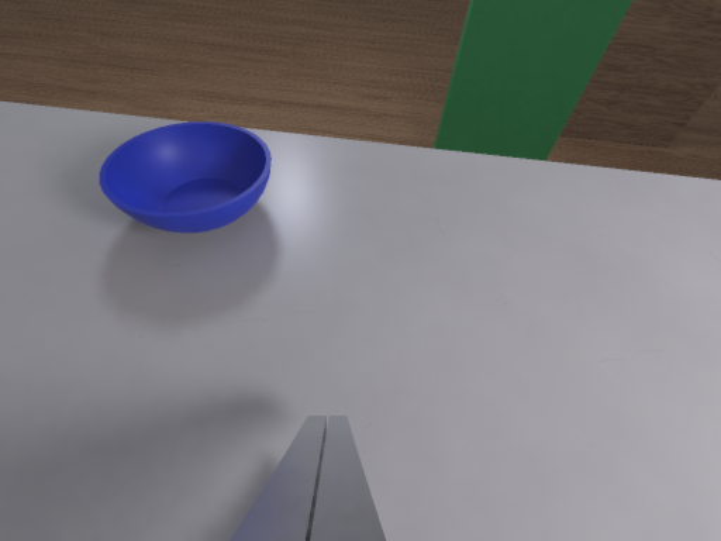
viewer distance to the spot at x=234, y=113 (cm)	155.3
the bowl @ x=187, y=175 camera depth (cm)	23.2
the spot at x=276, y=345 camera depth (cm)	16.7
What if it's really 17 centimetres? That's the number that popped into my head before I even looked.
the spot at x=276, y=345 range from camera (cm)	16.7
